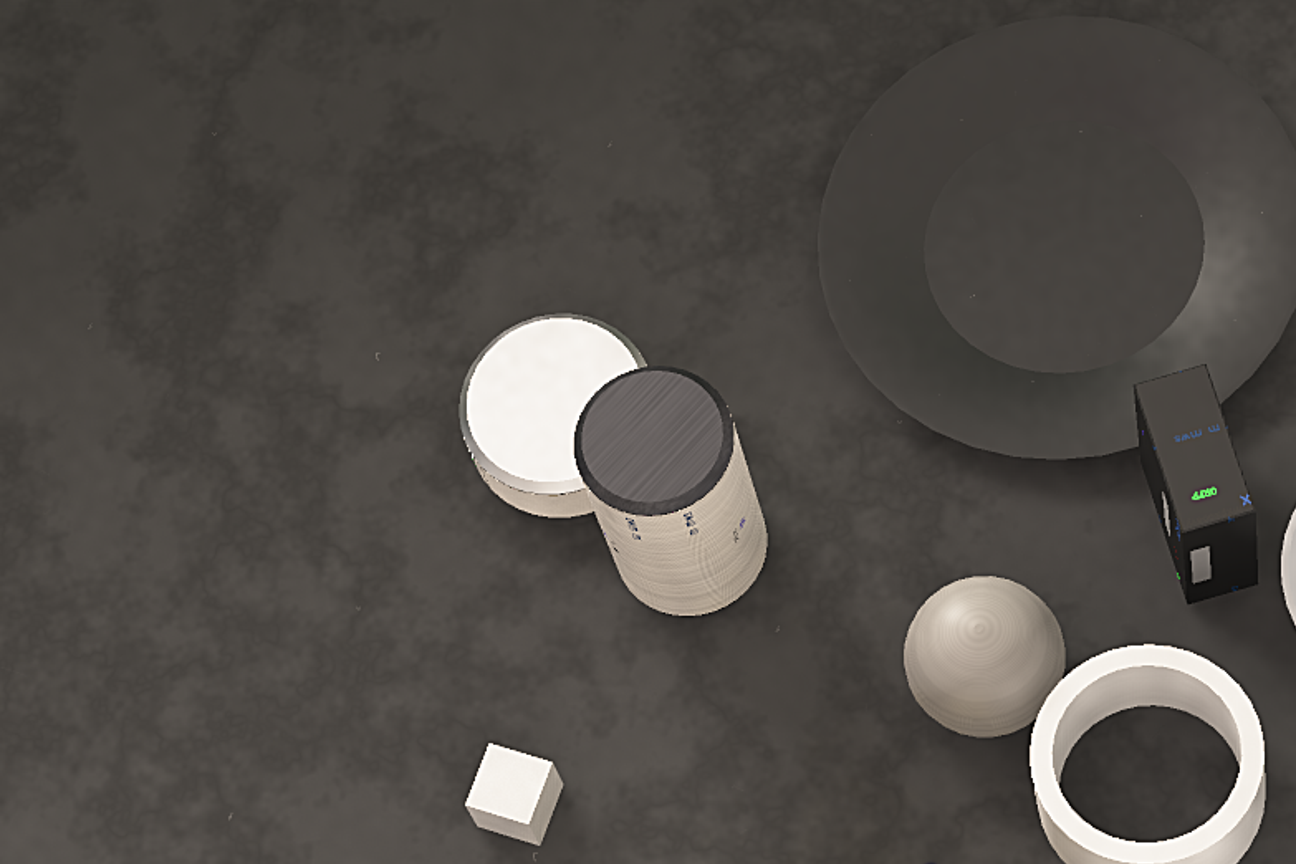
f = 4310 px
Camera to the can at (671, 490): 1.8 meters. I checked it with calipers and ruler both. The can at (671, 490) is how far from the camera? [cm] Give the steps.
Distance from the camera: about 180.0 cm (your figure)
Answer: 180.0 cm
